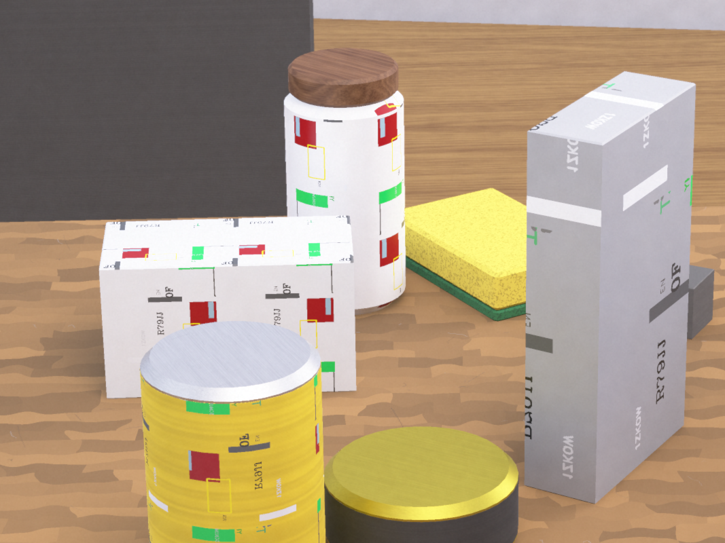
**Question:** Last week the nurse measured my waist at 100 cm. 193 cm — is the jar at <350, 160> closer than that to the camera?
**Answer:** yep

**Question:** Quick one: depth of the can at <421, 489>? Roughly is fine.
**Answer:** 110 cm

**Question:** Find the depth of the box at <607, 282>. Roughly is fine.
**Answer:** 112 cm

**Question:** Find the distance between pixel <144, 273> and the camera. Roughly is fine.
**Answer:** 124 cm

